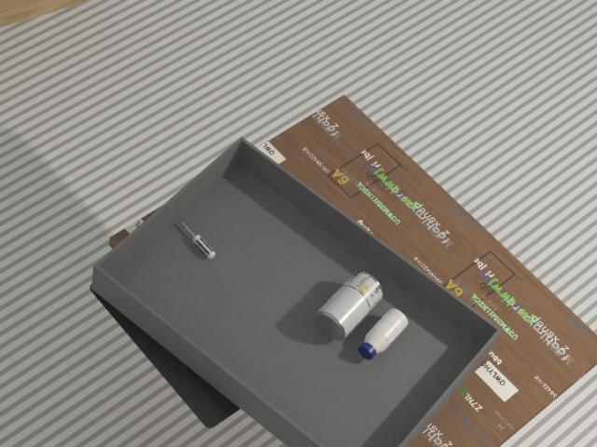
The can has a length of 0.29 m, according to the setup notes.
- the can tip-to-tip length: 0.29 m
